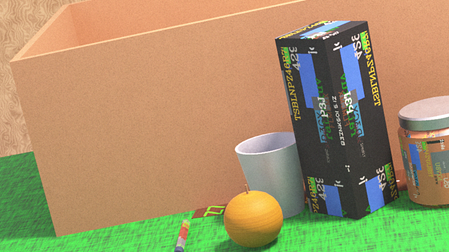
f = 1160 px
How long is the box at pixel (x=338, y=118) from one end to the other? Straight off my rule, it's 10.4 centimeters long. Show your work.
True span = 10.4 cm (from the question)
Answer: 10.4 cm
